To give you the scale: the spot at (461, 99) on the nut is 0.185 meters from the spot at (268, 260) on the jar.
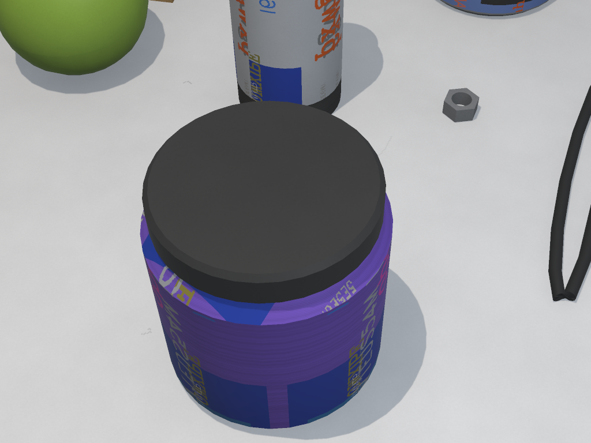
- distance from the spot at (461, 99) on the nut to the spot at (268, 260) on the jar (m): 0.185
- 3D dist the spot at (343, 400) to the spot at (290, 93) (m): 0.136
